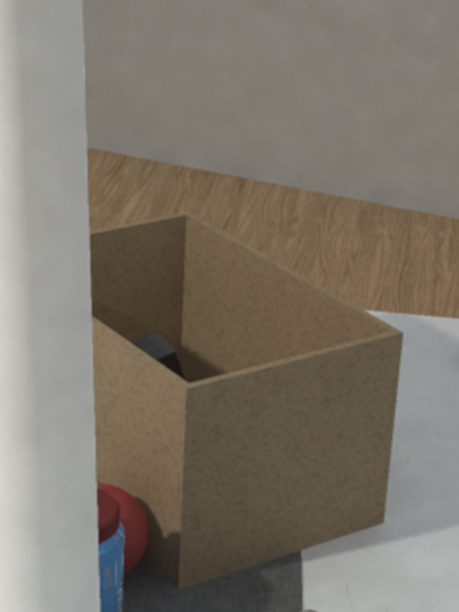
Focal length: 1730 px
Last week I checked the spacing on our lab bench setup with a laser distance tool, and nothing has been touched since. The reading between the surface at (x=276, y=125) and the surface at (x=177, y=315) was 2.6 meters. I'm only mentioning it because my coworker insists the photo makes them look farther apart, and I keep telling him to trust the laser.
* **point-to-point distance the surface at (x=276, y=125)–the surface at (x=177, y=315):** 2.6 meters
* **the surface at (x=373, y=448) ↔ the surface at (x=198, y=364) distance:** 0.3 meters
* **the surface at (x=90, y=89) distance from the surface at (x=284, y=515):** 3.1 meters
